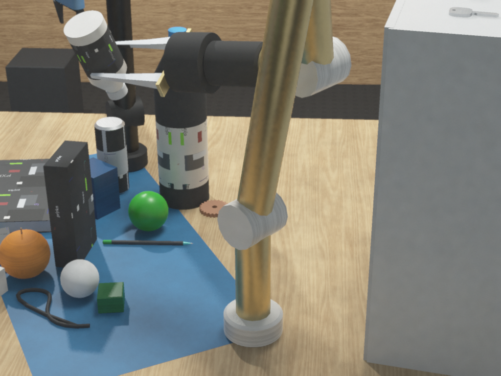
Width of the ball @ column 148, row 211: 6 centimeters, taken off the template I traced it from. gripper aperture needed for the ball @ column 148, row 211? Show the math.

Real span = 6.0 cm (from the question)
There's nothing to calculate: the width is 6.0 cm.
